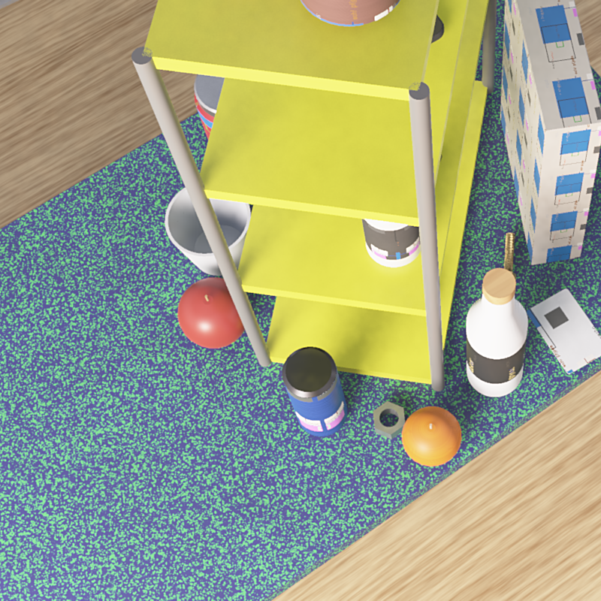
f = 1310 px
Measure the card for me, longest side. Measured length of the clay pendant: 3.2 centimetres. ~8.5 centimetres
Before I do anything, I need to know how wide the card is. ~5.3 centimetres
